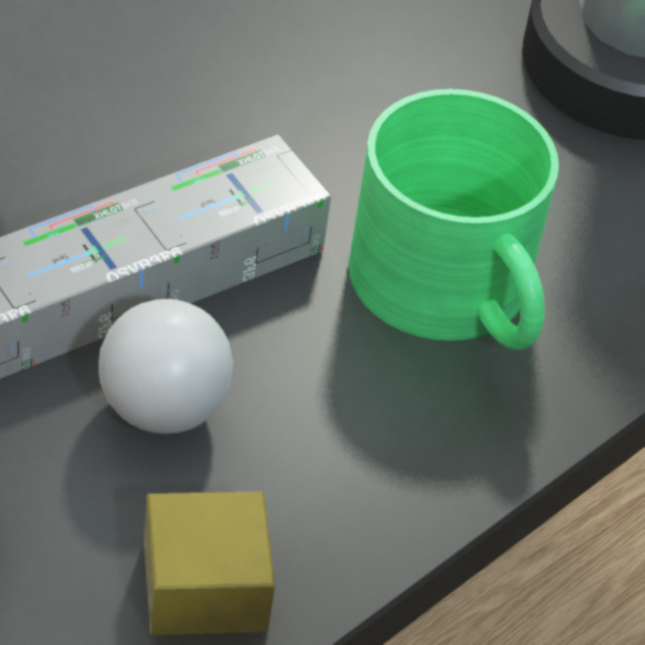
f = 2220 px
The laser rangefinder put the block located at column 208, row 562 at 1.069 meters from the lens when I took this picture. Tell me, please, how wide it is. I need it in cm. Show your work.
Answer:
Depth ≈ 106.9 cm (your figure)
Edges: (145, 564), (271, 561)
Apparent size = √((271 - 145)² + (564 - 561)²) = 126 px
Real size = depth × apparent size / focal length = 106.9 × 126 / 2220 = 6.1 cm
